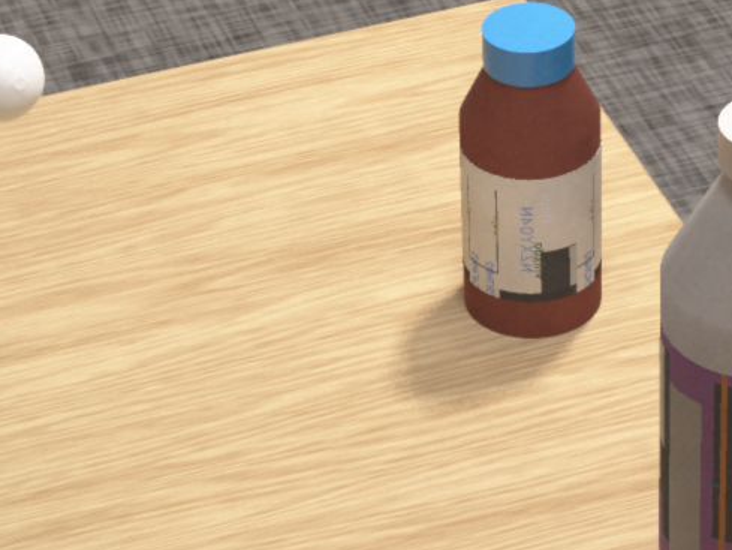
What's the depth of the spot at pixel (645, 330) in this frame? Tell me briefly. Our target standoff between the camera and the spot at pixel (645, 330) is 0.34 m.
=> That's 1.38 m.
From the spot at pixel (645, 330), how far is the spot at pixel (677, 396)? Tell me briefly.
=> approx 0.168 m
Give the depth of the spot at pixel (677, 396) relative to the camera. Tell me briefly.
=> It's 1.213 m away.
